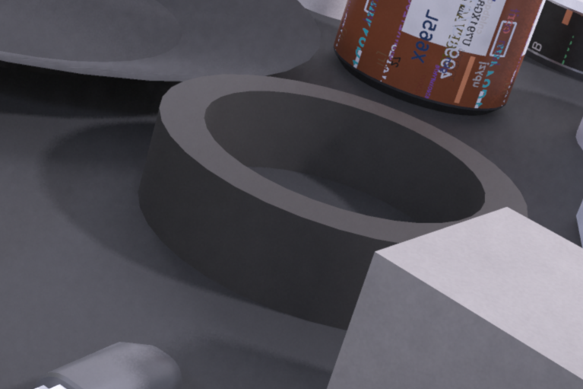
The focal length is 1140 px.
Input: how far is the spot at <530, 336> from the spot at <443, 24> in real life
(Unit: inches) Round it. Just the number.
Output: 10
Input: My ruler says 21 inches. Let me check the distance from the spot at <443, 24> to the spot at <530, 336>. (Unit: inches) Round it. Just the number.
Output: 21
